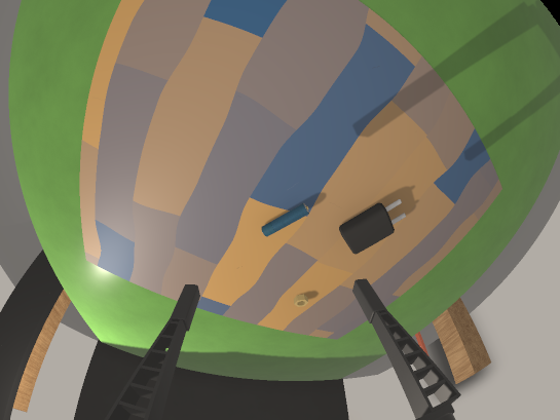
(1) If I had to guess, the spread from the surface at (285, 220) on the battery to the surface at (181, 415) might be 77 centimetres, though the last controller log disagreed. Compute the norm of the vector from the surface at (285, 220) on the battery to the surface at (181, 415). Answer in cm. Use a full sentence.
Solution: A straight line from the surface at (285, 220) on the battery to the surface at (181, 415) would be 60.6 centimetres long.
